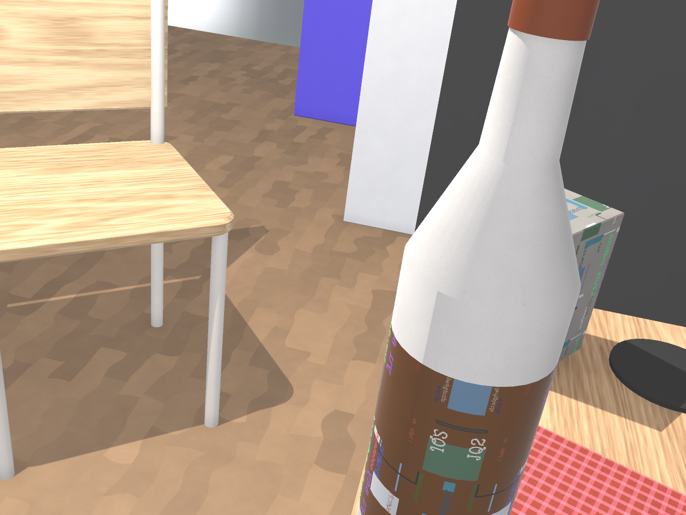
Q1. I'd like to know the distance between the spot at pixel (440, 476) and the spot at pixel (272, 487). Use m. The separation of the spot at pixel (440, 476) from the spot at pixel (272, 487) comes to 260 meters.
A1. It looks closer to 1.076 meters, so I'd double-check that 260 meters.

